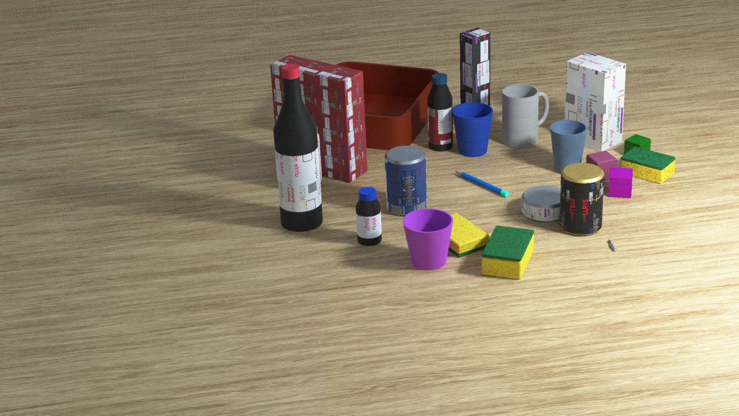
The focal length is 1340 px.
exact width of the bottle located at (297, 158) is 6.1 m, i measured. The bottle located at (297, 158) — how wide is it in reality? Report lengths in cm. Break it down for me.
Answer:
6.1 m can't be right, so I'll go by the picture.
Depth ~ 233.6 cm
Endpoints: (275, 149), (317, 146)
Size in the image = sqrt((317 - 275)**2 + (149 - 146)**2) = 42 px
True size = depth * size in the image / focal length = 233.6 * 42 / 1340 = 7.3 cm
